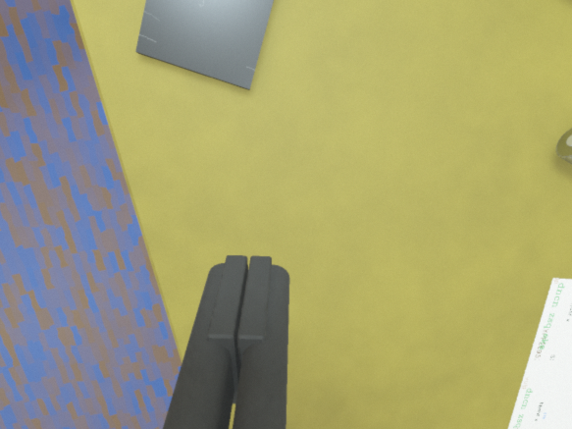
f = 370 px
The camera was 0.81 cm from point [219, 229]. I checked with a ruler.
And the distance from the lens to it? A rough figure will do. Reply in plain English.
0.81 cm can't be right. It looks like about 20 cm.
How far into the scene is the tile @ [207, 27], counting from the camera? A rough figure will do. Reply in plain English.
I'd estimate 17 cm.
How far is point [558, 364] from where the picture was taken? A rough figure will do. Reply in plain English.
It's about 24 cm away.
